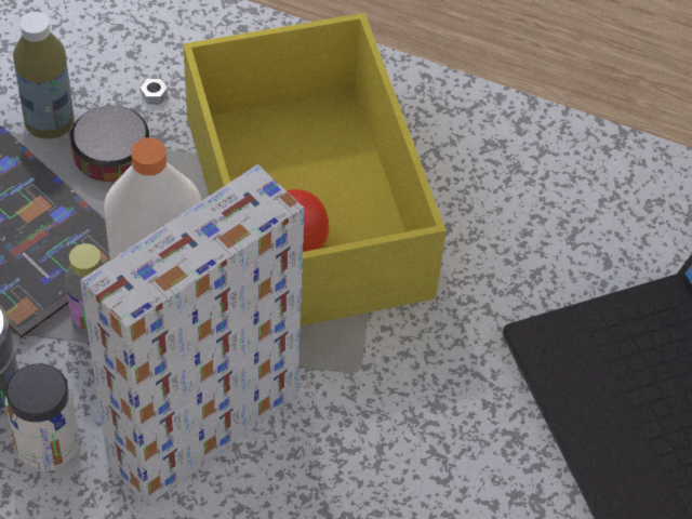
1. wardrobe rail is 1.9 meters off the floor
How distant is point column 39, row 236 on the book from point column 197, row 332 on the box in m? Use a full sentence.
The vector from point column 197, row 332 on the box to point column 39, row 236 on the book has a length of 0.4 meters.
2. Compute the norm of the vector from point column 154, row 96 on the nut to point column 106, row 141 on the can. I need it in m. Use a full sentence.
The straight-line distance between point column 154, row 96 on the nut and point column 106, row 141 on the can is 0.1 meters.
